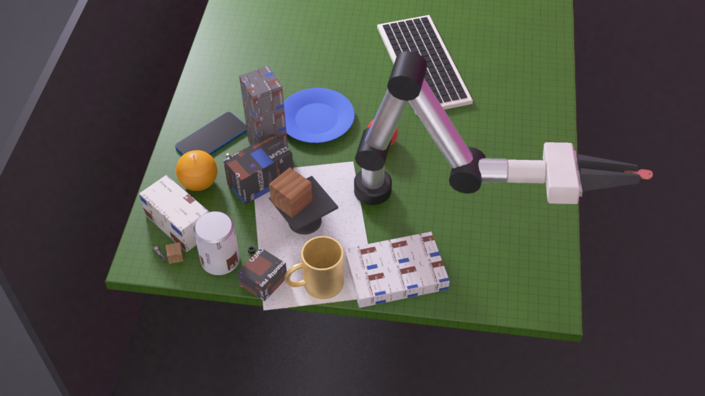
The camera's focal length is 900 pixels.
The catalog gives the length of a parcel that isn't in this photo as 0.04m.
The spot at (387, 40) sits 2.11m from the camera.
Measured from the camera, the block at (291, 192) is 1.69m away.
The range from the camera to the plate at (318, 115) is 1.97m.
